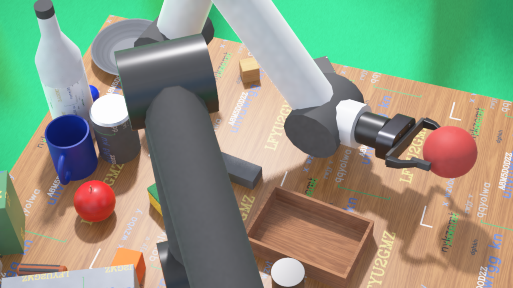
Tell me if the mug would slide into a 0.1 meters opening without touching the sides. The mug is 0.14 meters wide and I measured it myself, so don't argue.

no

